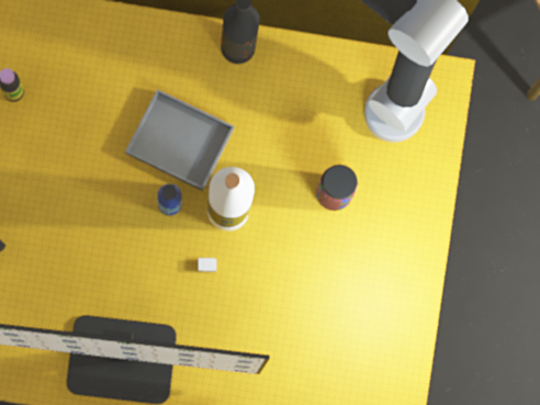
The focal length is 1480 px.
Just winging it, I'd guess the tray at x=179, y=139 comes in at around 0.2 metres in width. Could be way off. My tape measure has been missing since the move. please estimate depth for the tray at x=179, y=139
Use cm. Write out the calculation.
Real size ≈ 18.6 cm
Endpoints: (141, 121), (218, 159)
Size in pixels = √((218 - 141)² + (159 - 121)²) = 86 px
Depth = focal length · real size / size in pixels = 1480 · 18.6 / 86 = 320.1 cm
